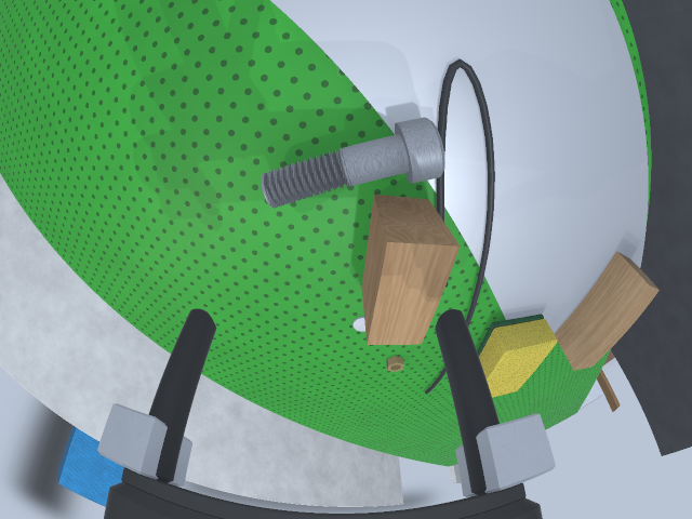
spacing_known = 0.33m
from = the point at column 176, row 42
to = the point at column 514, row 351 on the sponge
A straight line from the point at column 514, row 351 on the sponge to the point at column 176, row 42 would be 0.33m long.
